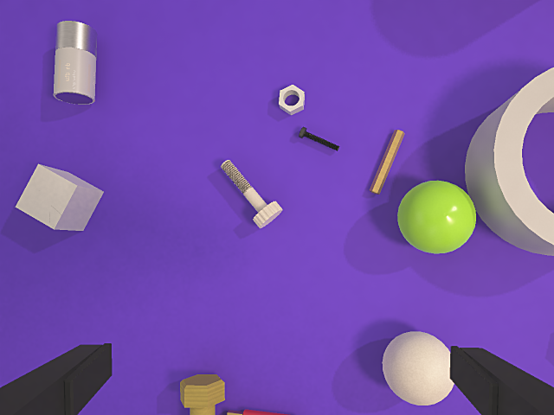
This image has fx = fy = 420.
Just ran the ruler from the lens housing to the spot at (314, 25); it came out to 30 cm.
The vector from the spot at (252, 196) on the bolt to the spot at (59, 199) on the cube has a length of 12.9 cm.
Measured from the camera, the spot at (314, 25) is 30 cm away.
